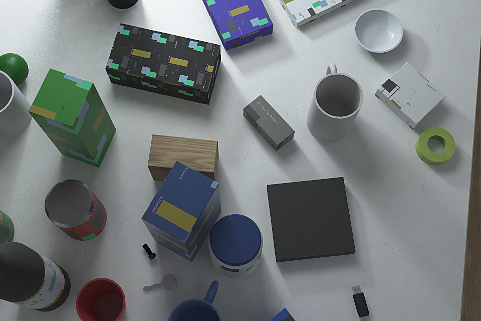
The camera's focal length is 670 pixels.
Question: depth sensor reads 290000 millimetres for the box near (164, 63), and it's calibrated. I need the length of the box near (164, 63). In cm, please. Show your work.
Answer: 290000 millimetres can't be right, so I'll go by the picture.
Depth ~ 112.2 cm
Opposite edges: (110, 51), (216, 75)
Apparent size = sqrt((216 - 110)**2 + (75 - 51)**2) = 109 px
Actual size = depth * apparent size / focal length = 112.2 * 109 / 670 = 18.3 cm
